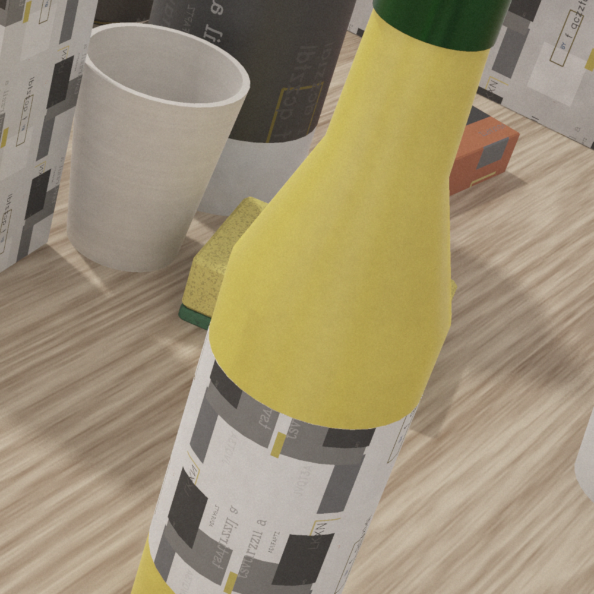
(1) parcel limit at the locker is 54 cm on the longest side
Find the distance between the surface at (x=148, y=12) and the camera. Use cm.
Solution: Its depth is about 79.3 cm.
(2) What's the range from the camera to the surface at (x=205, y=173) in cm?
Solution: The camera is 58 cm from the surface at (x=205, y=173).
